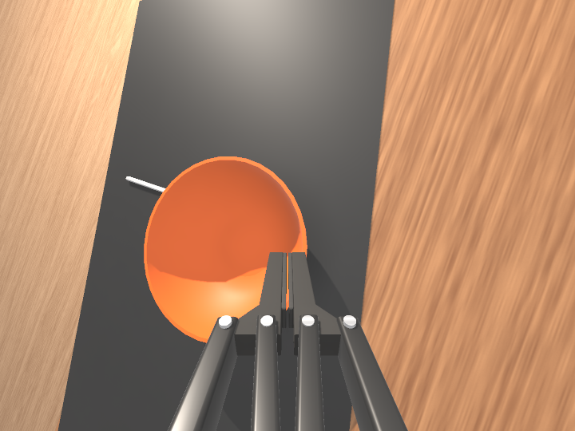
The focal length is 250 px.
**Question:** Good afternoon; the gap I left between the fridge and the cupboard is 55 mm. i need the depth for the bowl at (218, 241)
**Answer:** ~256 mm

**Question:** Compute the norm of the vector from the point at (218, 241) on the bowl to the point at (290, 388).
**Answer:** ~152 mm

